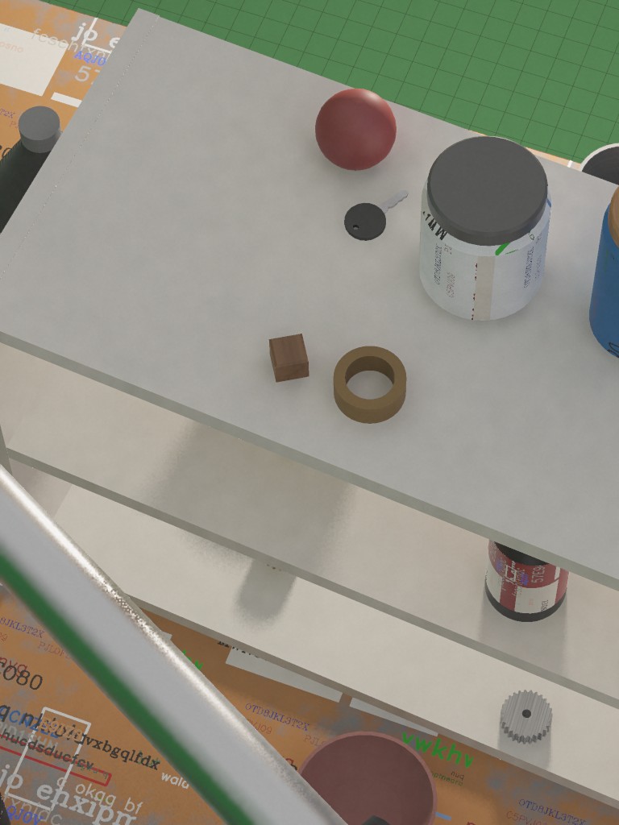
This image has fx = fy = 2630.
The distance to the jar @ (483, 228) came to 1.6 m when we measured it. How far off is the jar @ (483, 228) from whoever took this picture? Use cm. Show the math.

Depth = 160.0 cm (as stated)
So the depth is 160.0 cm.
